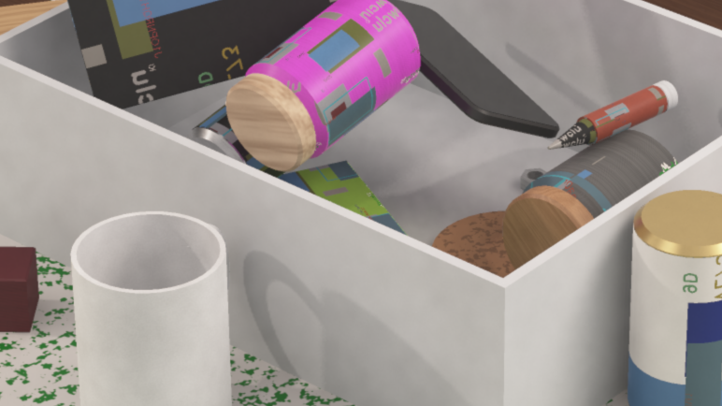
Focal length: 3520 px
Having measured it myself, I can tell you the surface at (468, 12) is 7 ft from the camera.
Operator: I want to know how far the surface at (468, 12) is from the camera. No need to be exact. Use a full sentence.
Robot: The surface at (468, 12) has a depth from the camera of 7 ft.
